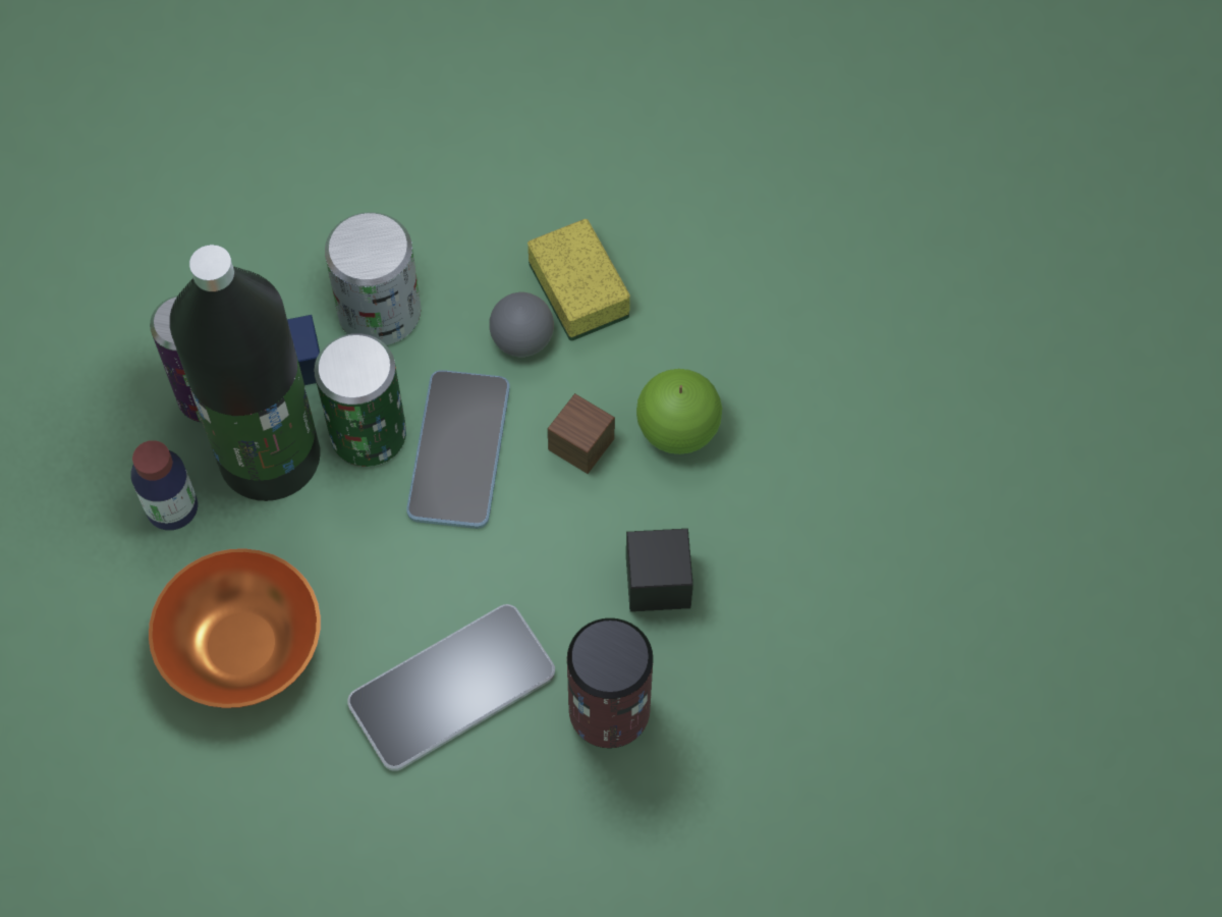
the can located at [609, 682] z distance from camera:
161 centimetres
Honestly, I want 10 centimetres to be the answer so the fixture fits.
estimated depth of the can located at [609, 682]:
161 centimetres
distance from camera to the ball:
183 centimetres
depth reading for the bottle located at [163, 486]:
173 centimetres
